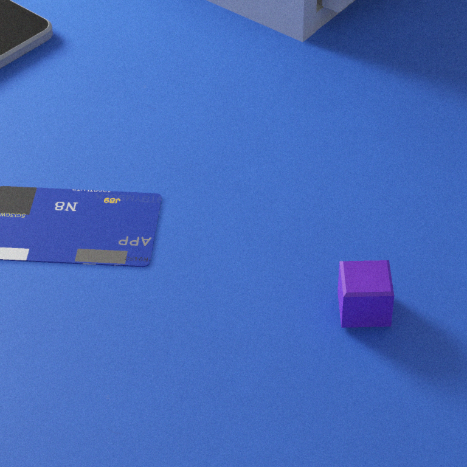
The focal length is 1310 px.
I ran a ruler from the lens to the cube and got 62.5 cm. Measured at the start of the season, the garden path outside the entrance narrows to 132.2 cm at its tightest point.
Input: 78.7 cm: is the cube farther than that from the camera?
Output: No.
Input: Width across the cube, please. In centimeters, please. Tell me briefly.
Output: 2.7 cm
